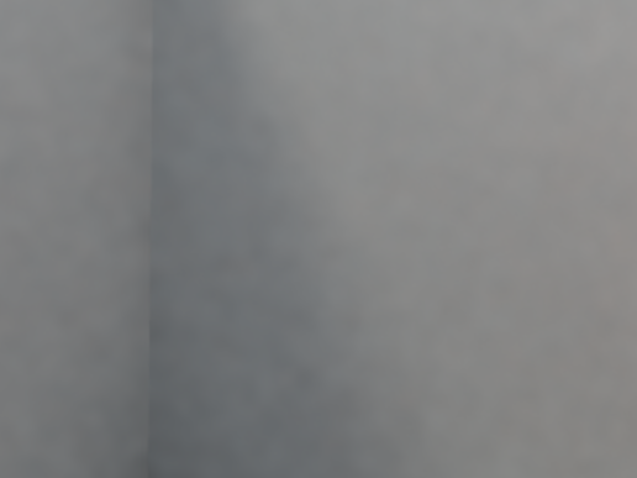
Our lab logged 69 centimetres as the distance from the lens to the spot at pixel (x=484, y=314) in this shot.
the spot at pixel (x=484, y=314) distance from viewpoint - 69 centimetres
